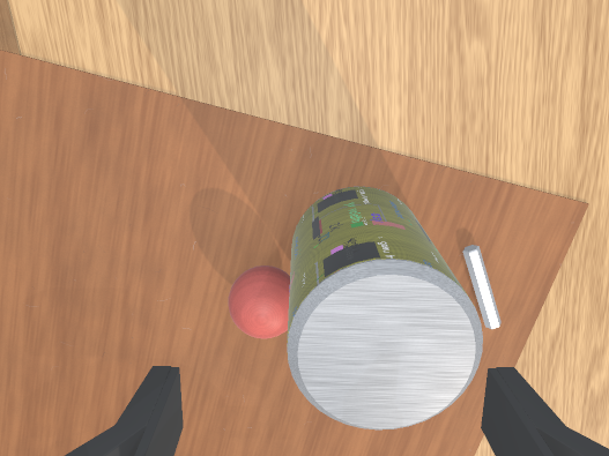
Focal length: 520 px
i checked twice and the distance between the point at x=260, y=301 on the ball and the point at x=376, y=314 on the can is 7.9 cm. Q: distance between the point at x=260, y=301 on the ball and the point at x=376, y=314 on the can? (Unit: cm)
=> 7.9 cm
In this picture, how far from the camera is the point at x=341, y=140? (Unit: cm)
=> 23.7 cm
